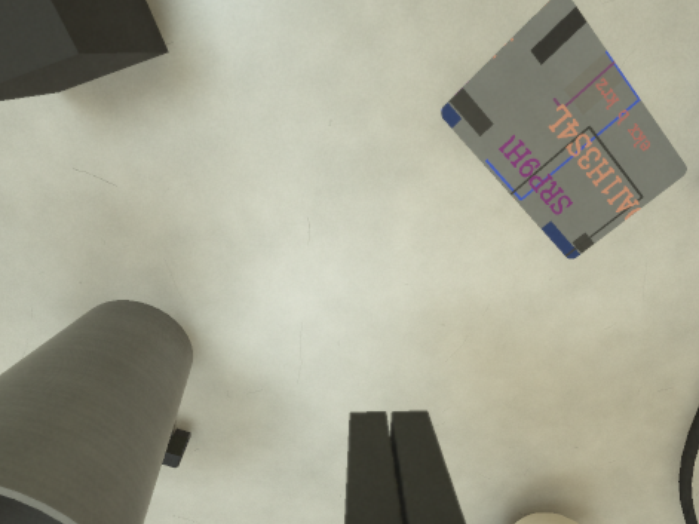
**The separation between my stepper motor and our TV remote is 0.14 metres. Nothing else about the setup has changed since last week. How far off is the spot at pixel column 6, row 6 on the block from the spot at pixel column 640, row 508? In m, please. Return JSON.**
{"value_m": 0.354}

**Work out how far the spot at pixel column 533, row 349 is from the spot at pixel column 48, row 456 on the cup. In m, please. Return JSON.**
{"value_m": 0.19}

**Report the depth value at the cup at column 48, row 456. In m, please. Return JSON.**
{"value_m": 0.117}

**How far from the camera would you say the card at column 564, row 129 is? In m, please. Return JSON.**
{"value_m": 0.167}

